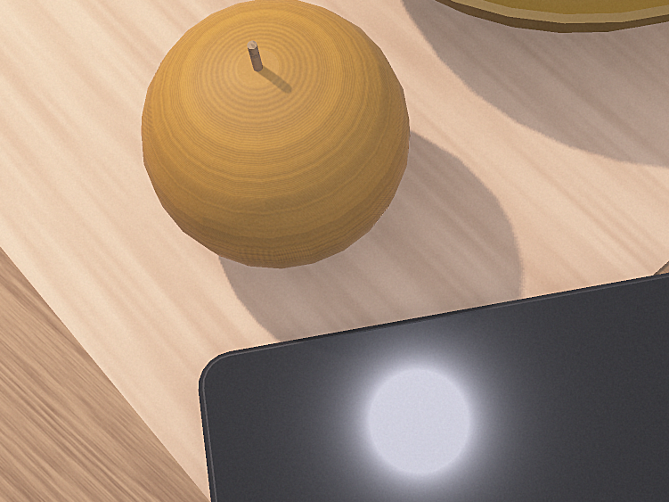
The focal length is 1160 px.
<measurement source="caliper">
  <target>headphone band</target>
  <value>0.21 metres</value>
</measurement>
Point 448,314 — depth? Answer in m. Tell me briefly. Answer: Seen from the camera, point 448,314 lies at a depth of 0.33 metres.
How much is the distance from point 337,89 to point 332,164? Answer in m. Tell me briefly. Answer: Taking depth into account, point 337,89 and point 332,164 are 0.019 metres apart.
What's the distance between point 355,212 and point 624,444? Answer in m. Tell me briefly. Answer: Taking depth into account, point 355,212 and point 624,444 are 0.094 metres apart.
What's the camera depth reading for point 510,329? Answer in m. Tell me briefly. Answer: Point 510,329 is at a depth of 0.326 metres.
